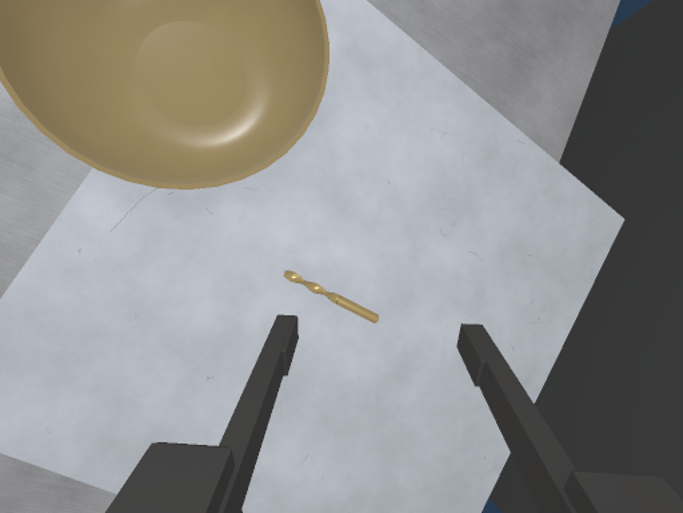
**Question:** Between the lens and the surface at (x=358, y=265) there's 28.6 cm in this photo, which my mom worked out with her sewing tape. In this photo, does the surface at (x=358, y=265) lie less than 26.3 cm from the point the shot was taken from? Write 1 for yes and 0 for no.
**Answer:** 0

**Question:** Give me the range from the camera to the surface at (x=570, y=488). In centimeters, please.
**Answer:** Roughly 6.6 cm.

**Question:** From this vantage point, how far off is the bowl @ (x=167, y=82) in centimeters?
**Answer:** Roughly 24.1 cm.

